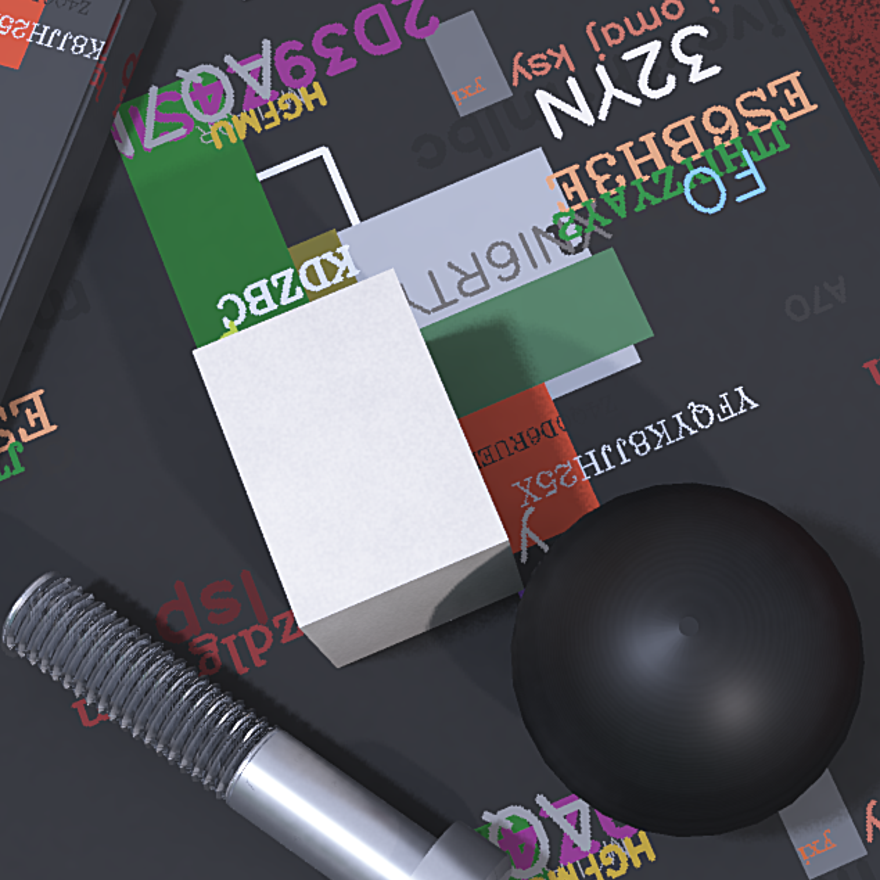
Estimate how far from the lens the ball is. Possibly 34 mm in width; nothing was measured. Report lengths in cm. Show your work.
Physical size ≈ 5.4 cm
Edge pixels: (561, 534), (811, 784)
Apparent size = √((811 - 561)² + (784 - 534)²) = 354 px
Focal length ≈ 2050 px
Distance from the camera = focal length × physical size / apparent size = 2050 × 5.4 / 354 = 31.3 cm
